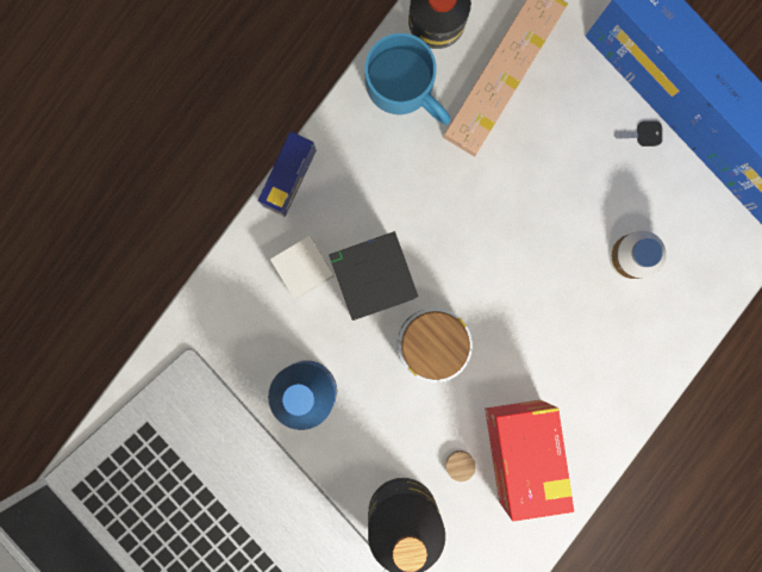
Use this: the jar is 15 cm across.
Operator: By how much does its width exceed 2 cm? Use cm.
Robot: 13
